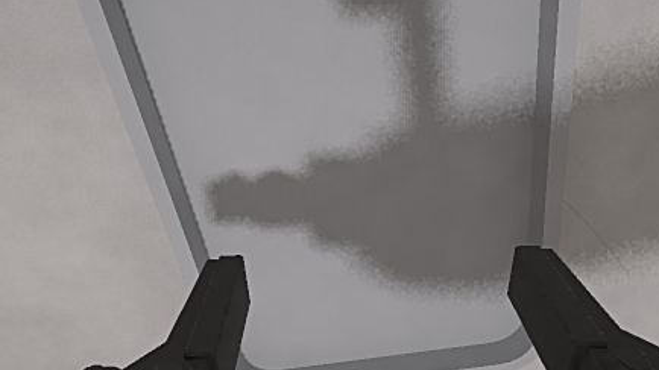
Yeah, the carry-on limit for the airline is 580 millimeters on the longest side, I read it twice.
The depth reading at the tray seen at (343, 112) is 162 millimeters.
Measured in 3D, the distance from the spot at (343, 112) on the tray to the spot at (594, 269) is 138 millimeters.
